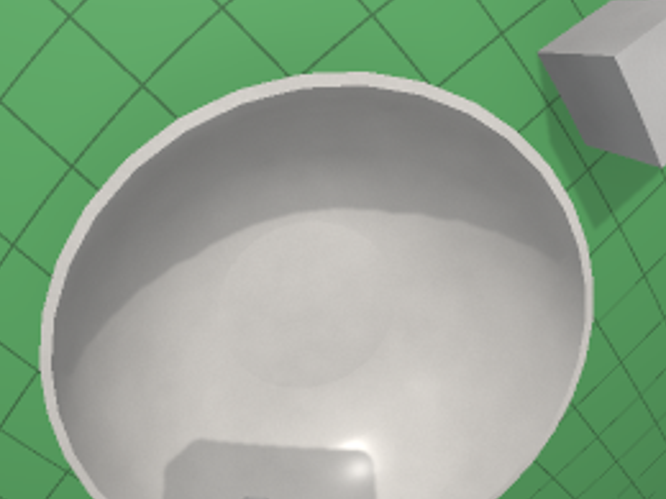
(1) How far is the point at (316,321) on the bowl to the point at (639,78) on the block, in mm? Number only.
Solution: 129
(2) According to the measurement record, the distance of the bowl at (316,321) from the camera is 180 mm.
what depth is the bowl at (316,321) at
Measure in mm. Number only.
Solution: 180
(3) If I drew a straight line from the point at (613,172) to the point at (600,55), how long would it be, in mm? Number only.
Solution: 68
